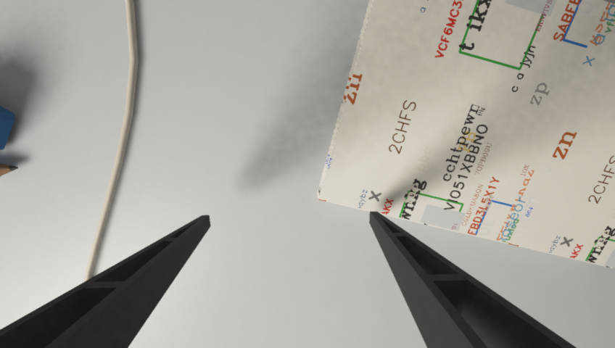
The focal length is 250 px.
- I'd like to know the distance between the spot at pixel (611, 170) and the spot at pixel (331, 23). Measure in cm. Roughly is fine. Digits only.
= 16
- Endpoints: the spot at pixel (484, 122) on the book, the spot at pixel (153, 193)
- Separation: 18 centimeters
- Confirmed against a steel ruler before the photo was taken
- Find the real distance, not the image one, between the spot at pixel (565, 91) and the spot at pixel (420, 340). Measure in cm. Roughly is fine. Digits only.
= 17
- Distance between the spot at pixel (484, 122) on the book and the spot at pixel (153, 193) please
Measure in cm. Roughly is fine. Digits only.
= 18
